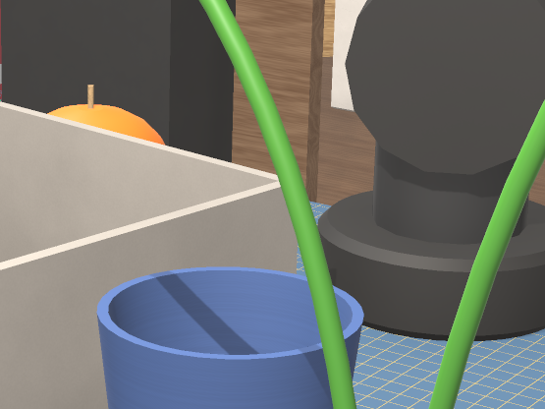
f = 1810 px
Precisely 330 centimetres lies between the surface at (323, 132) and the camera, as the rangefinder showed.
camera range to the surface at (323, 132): 330 centimetres
